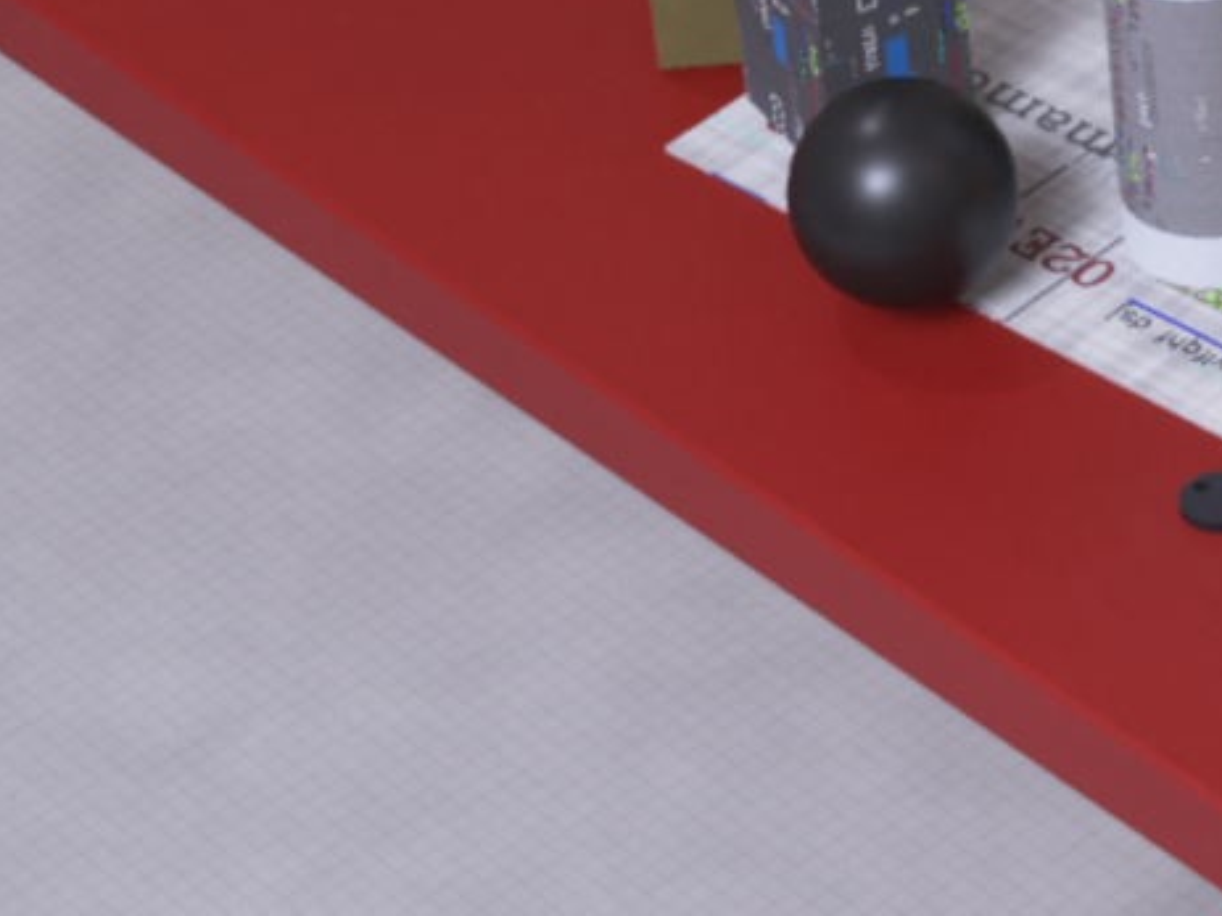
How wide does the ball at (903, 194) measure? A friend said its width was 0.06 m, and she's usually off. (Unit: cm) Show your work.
Distance from the camera ≈ 141.7 cm
Endpoints: (801, 142), (1007, 245)
Size in pixels = √((1007 - 801)² + (245 - 142)²) = 230 px
Focal length ≈ 5920 px
True size = distance from the camera · size in pixels / focal length = 141.7 · 230 / 5920 = 5.5 cm
